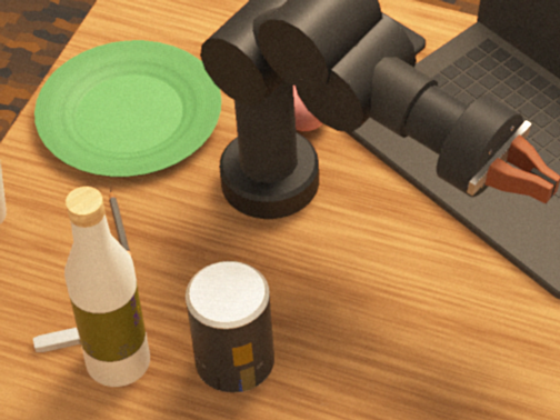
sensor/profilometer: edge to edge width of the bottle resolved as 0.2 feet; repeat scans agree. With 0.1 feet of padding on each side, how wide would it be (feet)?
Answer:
That would be 0.4 feet.
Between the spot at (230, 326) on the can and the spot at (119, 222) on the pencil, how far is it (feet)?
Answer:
I get 0.9 feet.
